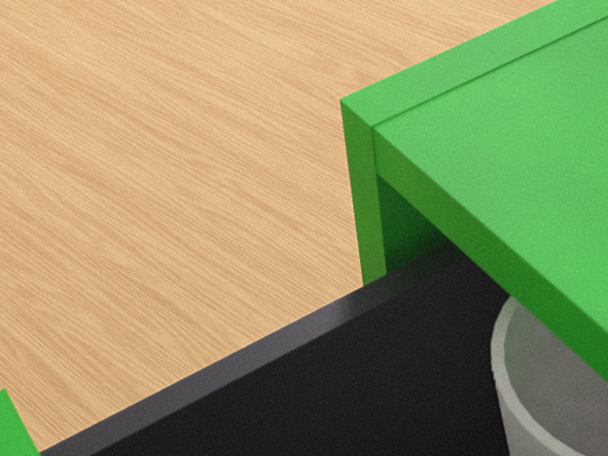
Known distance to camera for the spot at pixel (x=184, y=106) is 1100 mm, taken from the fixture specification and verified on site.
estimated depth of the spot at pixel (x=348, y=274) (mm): 907
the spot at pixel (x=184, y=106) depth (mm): 1100
